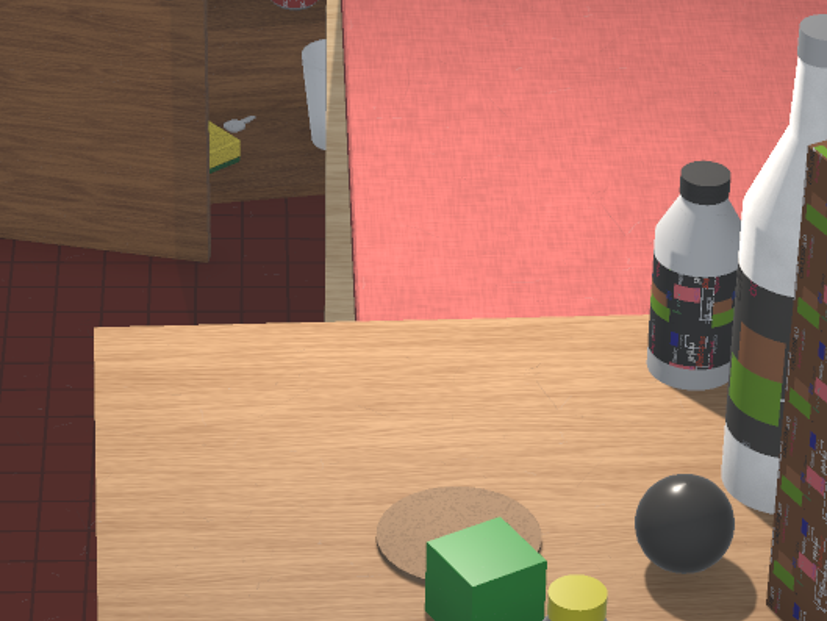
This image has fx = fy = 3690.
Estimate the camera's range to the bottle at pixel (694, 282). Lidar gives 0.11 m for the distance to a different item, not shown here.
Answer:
2.21 m
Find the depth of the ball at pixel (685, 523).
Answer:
2.06 m
